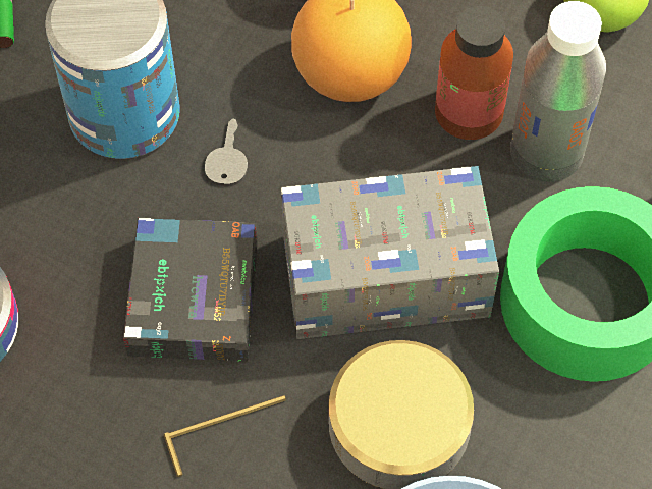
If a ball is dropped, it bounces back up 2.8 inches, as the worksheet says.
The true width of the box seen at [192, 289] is 3 inches.
